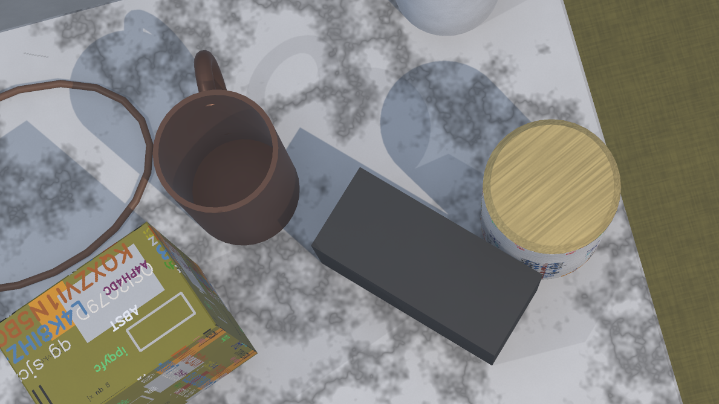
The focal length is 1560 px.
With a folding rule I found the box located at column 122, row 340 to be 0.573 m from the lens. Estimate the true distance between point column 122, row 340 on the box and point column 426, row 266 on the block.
I get 0.134 m.
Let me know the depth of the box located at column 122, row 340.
0.573 m from the camera.
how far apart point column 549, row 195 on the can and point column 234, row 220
0.128 m
